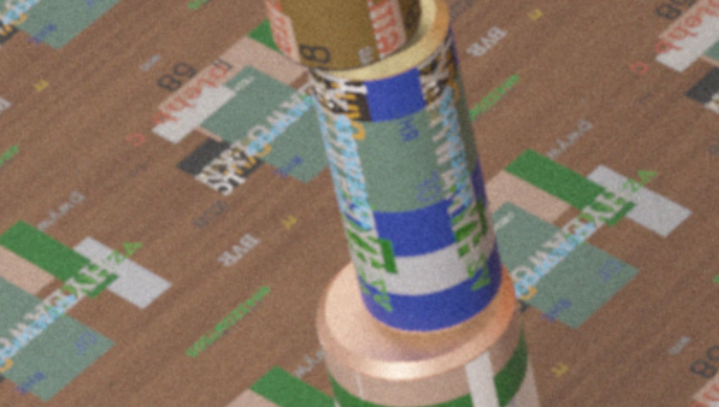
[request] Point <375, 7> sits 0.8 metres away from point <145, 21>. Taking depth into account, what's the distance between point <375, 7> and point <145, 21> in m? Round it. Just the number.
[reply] 0.8
